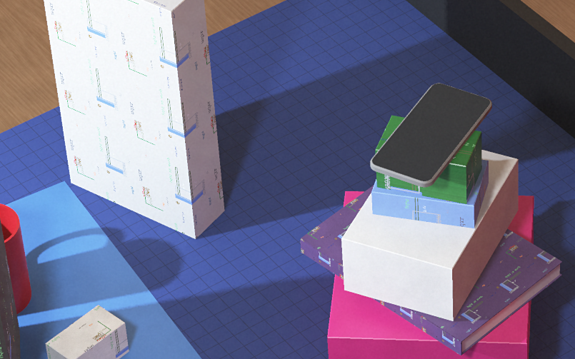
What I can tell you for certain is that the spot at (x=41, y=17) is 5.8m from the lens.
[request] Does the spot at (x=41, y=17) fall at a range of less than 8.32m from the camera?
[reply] yes
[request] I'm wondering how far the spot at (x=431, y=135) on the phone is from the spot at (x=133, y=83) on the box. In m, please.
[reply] about 0.5m
